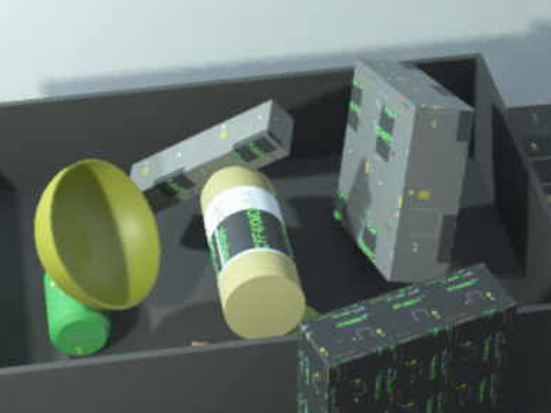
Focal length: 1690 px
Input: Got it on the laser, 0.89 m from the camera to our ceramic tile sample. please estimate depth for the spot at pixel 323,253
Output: about 1.79 m
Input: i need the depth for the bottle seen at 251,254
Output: about 1.57 m
